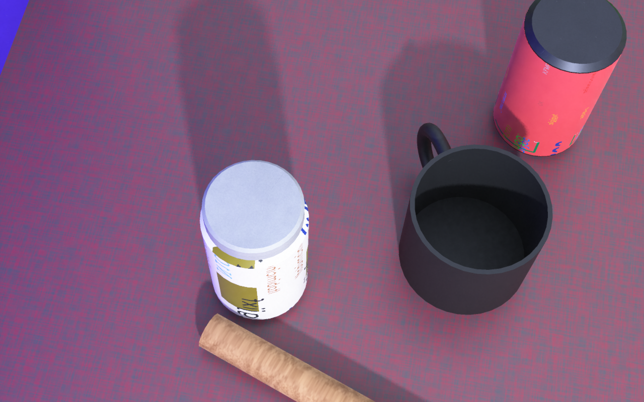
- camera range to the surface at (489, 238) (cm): 70.7
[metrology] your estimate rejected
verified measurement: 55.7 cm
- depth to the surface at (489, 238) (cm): 55.7
